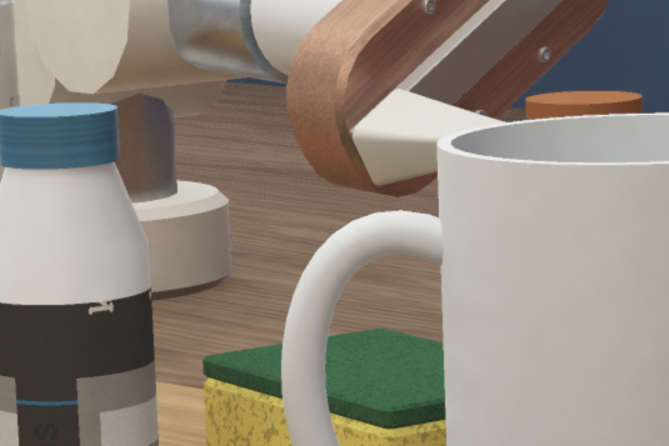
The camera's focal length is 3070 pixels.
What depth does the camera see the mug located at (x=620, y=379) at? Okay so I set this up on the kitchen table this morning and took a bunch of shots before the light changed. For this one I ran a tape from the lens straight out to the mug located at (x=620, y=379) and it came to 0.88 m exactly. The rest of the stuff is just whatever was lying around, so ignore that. 0.88 m
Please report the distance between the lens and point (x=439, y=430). Roughly 1.11 m
